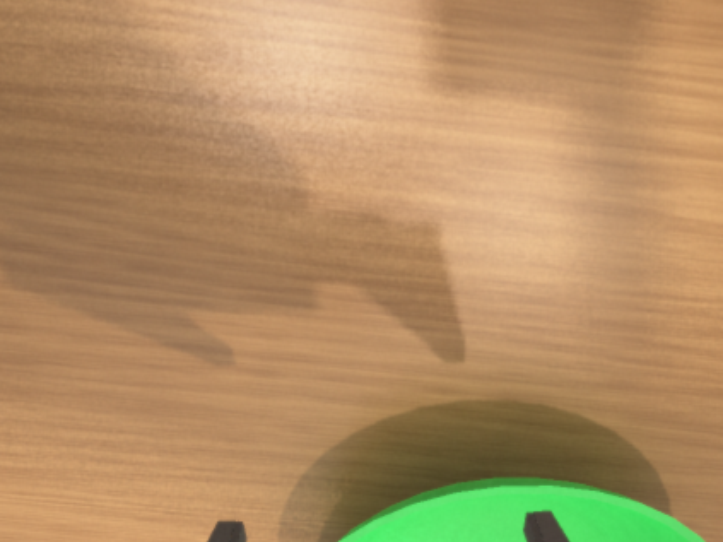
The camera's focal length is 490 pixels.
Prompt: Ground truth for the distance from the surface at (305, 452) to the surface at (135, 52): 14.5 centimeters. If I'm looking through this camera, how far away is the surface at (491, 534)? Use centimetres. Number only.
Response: 19.6

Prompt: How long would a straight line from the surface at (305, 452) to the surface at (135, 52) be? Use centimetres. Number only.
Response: 14.5

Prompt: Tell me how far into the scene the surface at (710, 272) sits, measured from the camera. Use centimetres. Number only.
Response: 15.3

